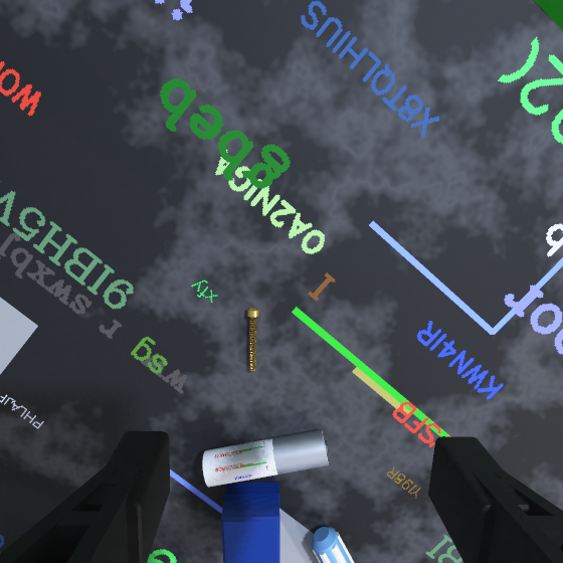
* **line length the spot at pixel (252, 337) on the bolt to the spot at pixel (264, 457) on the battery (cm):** 6
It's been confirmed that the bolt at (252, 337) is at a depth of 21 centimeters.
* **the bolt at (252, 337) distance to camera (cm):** 21
